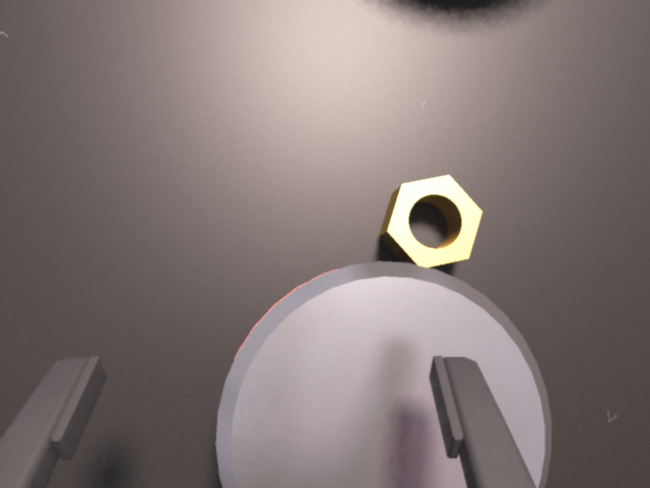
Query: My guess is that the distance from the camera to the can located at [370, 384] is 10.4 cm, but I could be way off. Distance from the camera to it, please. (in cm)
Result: 12.2
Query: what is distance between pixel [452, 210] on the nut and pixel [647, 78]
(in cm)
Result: 8.9
